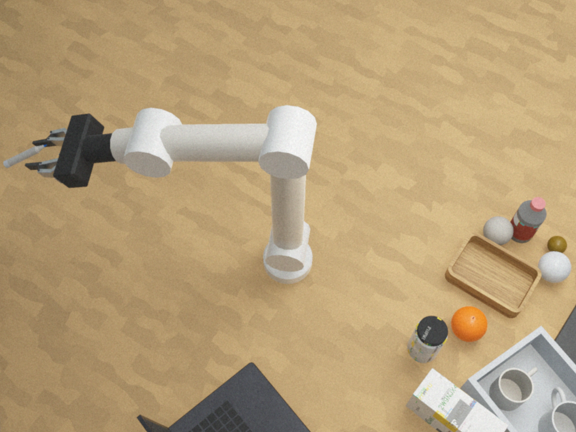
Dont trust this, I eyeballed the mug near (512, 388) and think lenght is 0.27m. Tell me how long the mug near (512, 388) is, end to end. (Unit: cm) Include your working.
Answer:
Distance ≈ 145.3 cm
Endpoints: (494, 402), (537, 368)
Size in pixels = √((537 − 494)² + (402 − 368)²) = 55 px
Focal length ≈ 710 px
Physical size = distance × size in pixels ÷ focal length = 145.3 × 55 ÷ 710 = 11.3 cm
